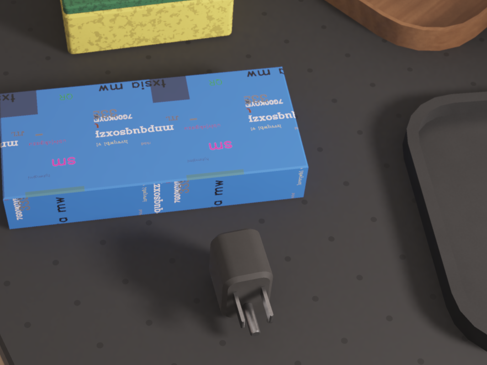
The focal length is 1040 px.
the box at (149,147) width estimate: 2.8 in
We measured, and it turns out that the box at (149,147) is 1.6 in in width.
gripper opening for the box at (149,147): 1.6 in
